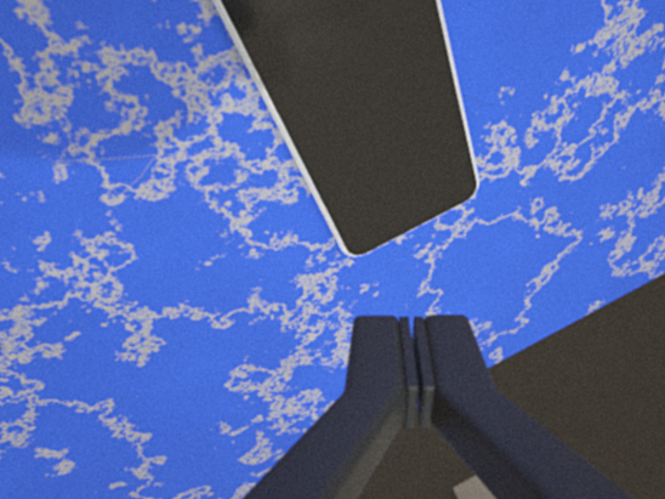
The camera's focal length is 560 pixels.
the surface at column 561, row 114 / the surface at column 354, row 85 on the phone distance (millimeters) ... 107
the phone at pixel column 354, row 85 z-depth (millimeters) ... 199
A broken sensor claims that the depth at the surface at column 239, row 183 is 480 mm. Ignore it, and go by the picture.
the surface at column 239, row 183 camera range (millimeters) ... 220
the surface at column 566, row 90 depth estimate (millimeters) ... 242
